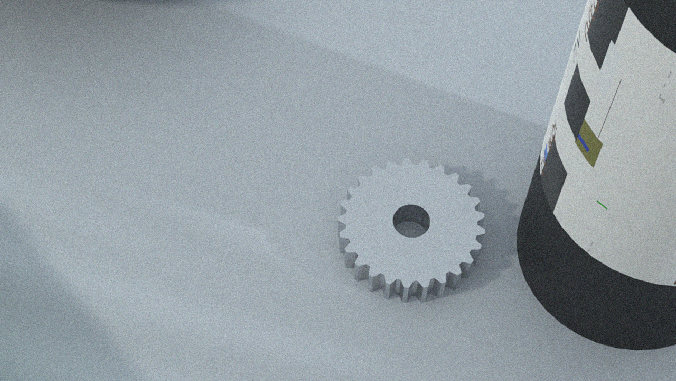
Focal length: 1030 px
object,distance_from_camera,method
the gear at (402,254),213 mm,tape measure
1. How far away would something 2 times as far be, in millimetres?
426
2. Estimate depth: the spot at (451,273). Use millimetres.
211
